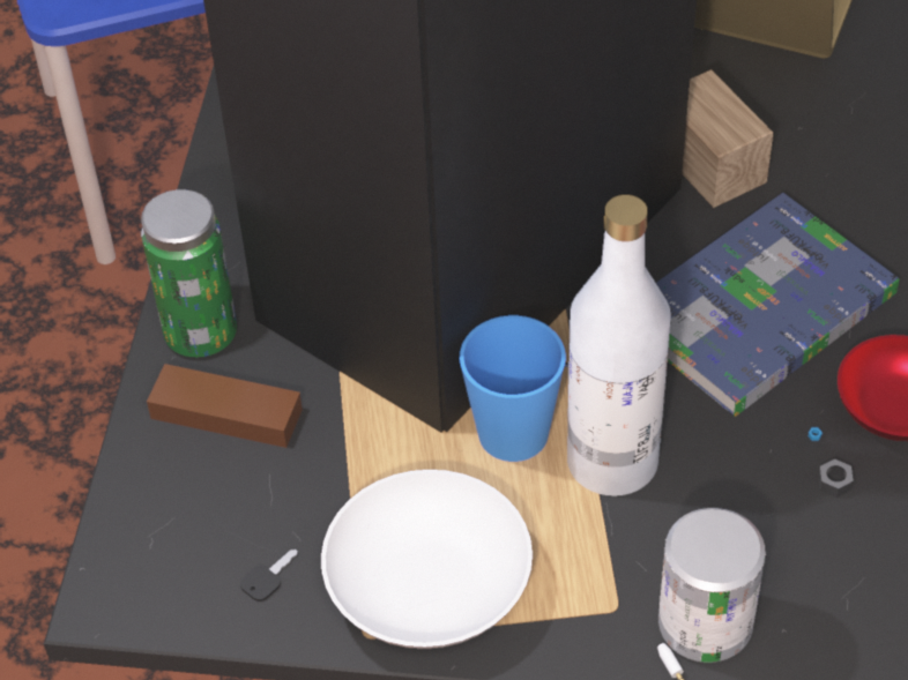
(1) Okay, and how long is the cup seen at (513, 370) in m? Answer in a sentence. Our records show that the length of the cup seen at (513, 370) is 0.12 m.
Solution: The span of the cup seen at (513, 370) along its longest direction is 0.12 m.
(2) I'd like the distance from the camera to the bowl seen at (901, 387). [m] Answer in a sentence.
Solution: The camera depth at the bowl seen at (901, 387) is 1.73 m.
